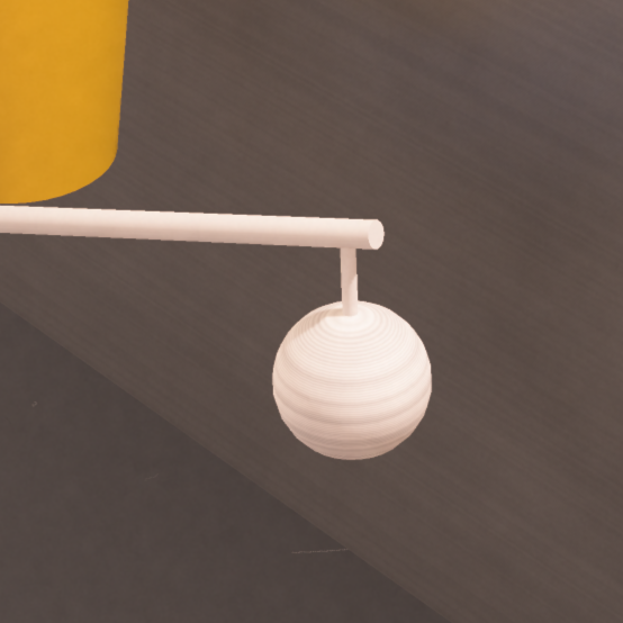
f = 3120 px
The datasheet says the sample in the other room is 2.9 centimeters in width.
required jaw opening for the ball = 3.9 centimeters
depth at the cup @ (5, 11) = 91.9 centimeters
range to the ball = 76.2 centimeters
